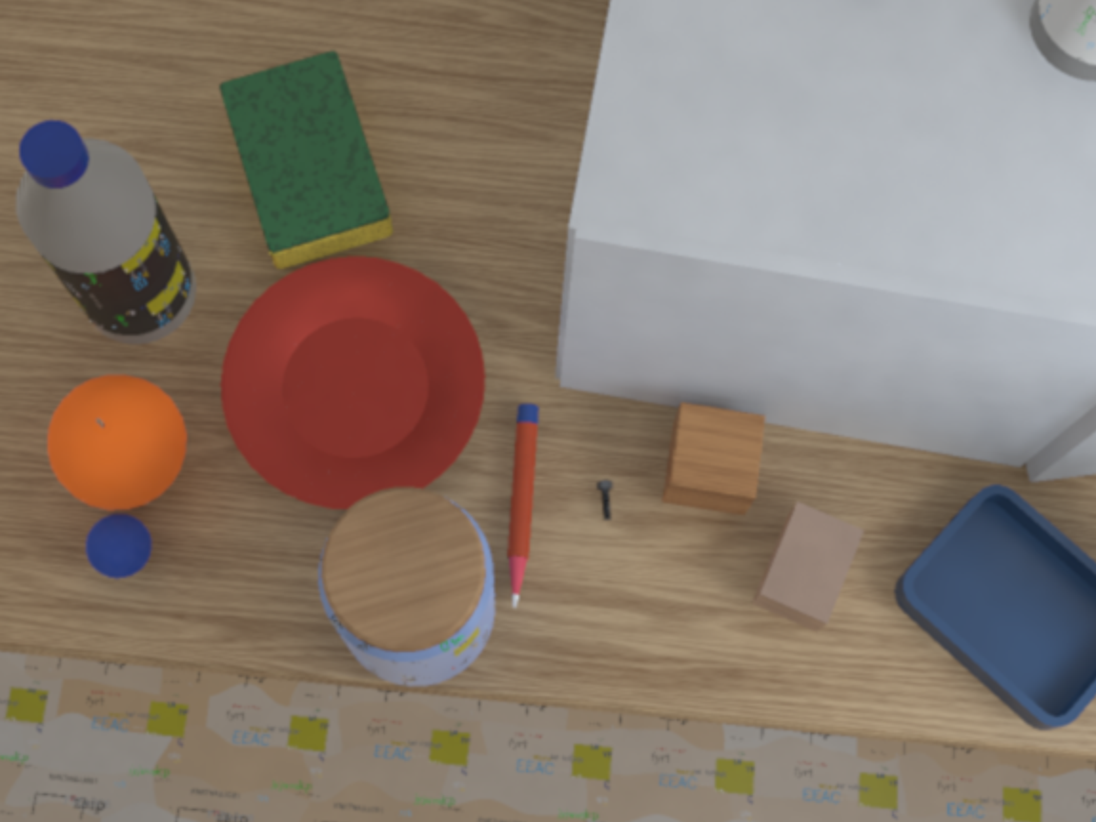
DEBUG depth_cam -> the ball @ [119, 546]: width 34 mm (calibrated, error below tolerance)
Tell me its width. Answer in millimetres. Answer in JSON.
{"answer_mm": 34}
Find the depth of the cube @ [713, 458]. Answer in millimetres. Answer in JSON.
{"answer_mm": 882}
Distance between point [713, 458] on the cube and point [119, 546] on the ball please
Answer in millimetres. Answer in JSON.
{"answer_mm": 322}
